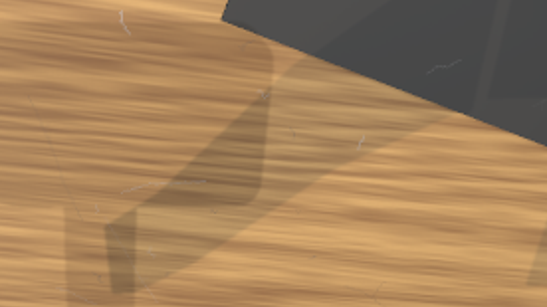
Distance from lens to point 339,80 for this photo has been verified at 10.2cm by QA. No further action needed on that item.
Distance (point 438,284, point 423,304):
0.6cm
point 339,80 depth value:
10.2cm
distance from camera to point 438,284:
12.4cm
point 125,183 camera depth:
10.8cm
